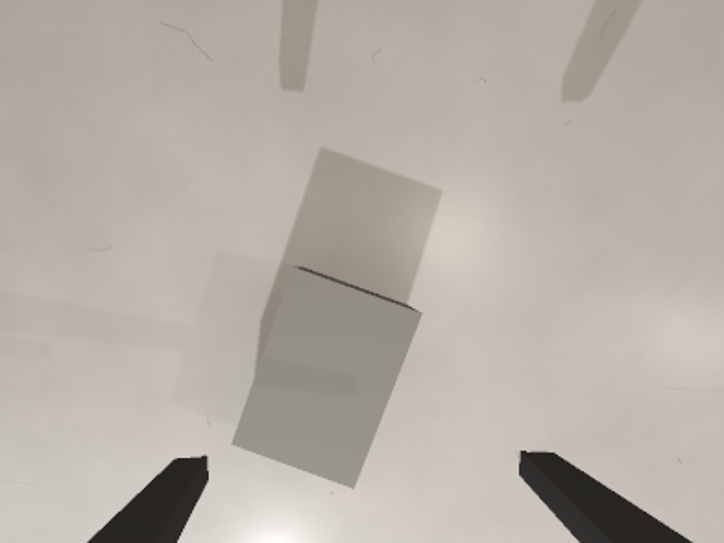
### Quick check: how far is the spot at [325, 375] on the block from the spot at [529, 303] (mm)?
Roughly 97mm in a straight line.

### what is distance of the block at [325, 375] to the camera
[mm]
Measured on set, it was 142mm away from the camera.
142mm.

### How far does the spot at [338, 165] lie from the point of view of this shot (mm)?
It's 173mm away.

